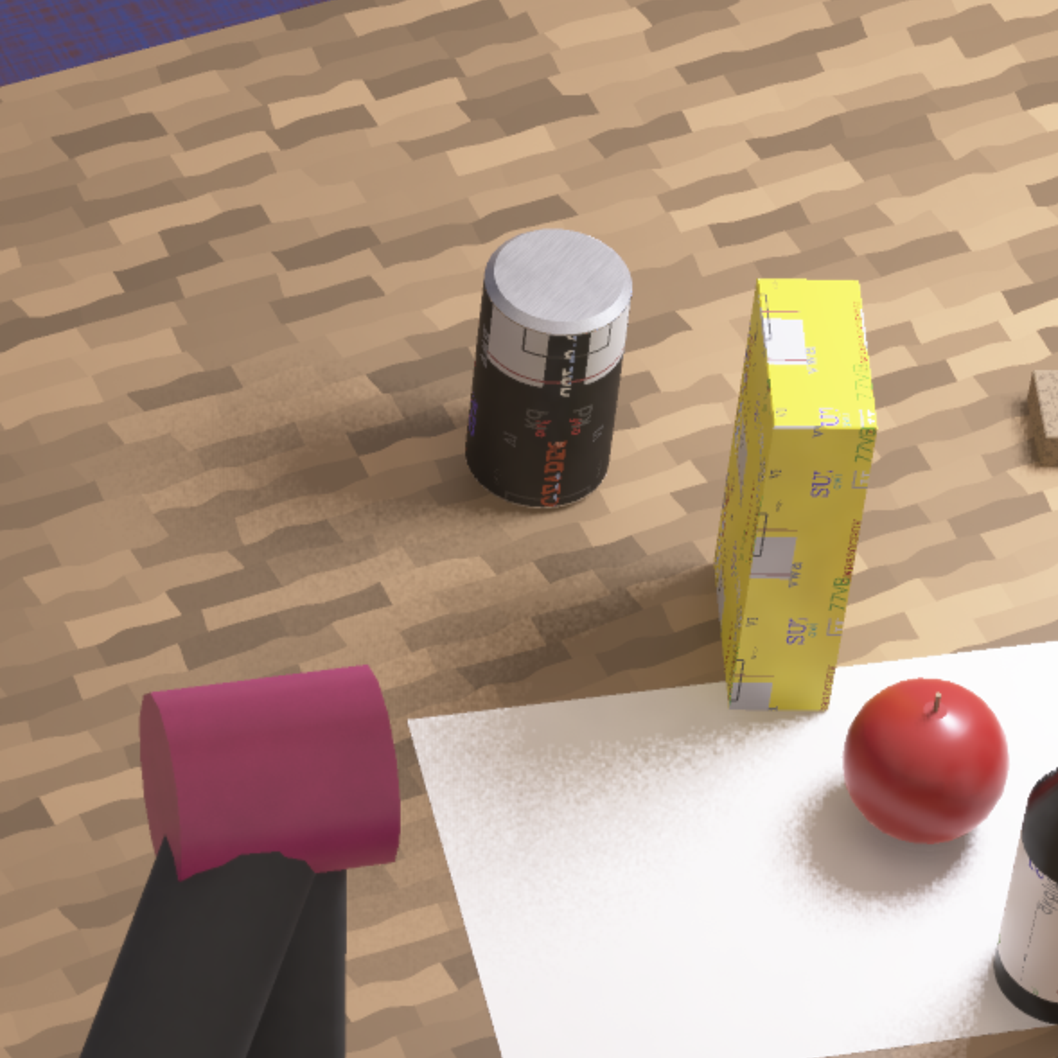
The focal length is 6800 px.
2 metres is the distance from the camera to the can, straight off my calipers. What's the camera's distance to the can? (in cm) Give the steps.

Depth = 200.0 cm (given)
Answer: 200.0 cm
